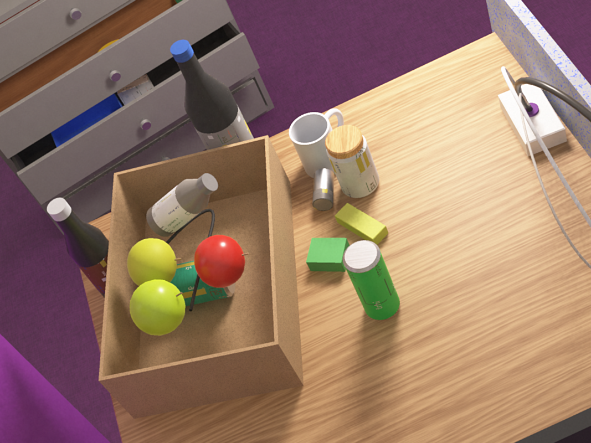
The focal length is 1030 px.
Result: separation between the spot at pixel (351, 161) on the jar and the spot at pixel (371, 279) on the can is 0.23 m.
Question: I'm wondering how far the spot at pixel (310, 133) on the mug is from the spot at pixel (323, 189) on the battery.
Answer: 0.11 m

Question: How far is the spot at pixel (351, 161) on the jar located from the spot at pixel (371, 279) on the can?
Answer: 0.23 m

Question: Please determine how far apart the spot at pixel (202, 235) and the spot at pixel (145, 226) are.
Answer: 0.11 m

